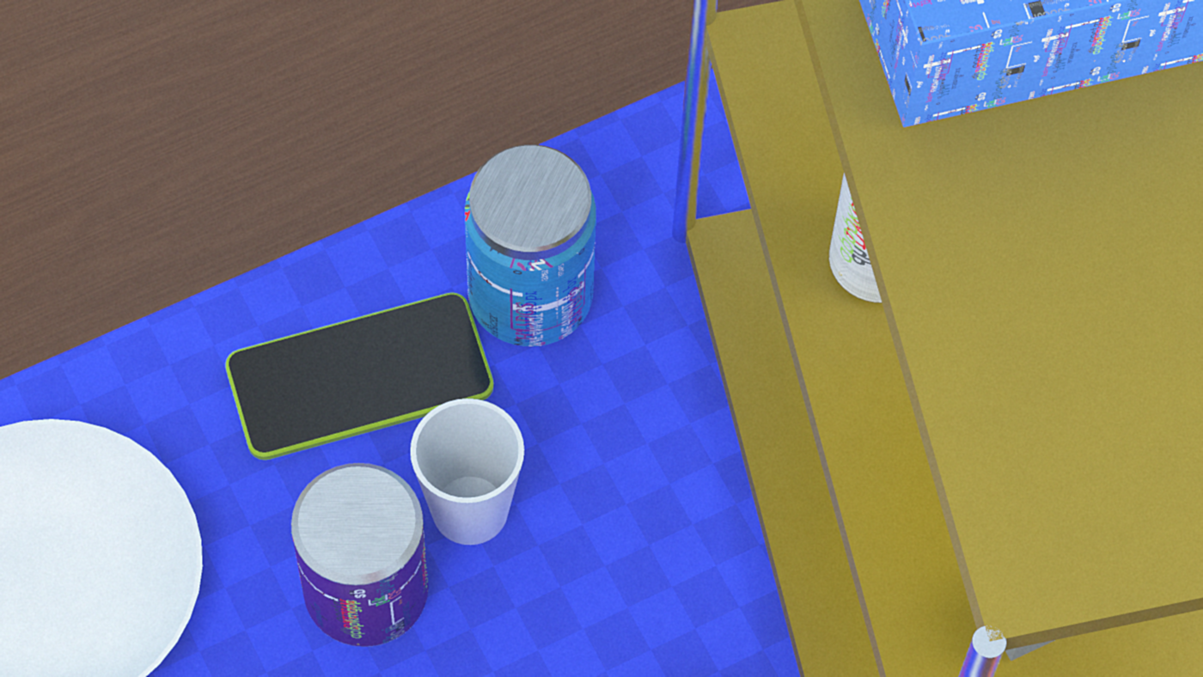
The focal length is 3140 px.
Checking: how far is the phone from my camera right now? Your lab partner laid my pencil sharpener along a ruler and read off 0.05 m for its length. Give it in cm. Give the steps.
True size ≈ 15.4 cm
Opposite edges: (237, 408), (480, 342)
Size in pixels = √((480 - 237)² + (408 - 342)²) = 252 px
Distance = focal length × true size / size in pixels = 3140 × 15.4 / 252 = 191.9 cm
